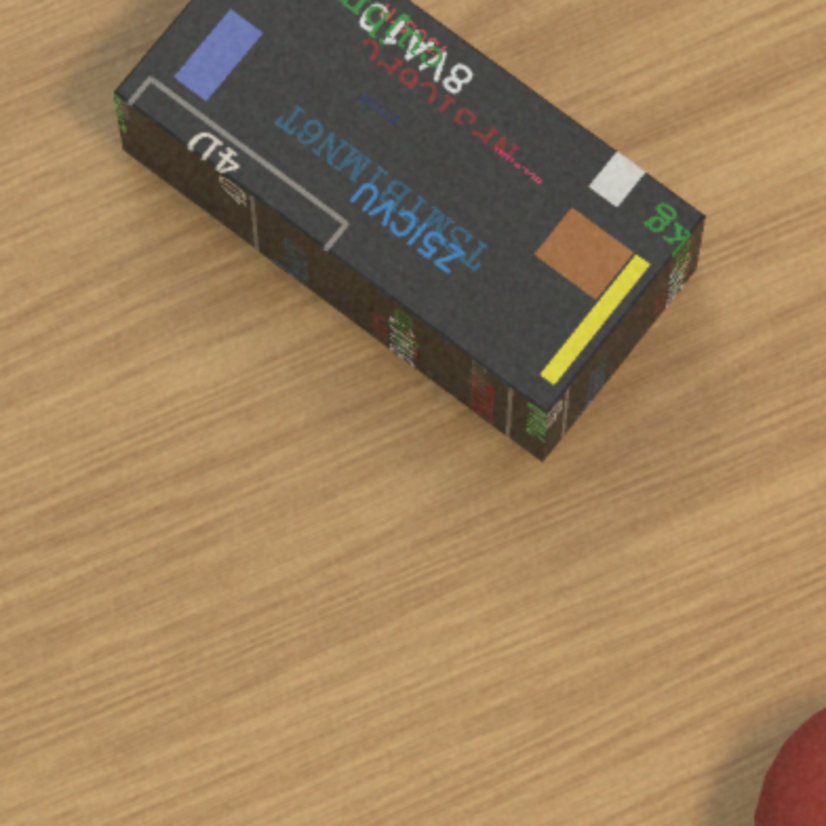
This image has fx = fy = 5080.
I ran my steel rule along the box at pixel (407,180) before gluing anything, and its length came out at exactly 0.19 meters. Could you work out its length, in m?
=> The span of the box at pixel (407,180) along its longest direction is 0.19 meters.
